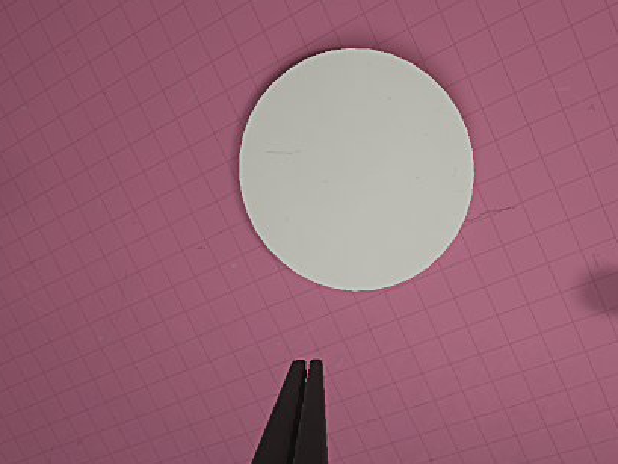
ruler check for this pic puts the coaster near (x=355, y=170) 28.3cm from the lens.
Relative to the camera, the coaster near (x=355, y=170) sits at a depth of 28.3cm.
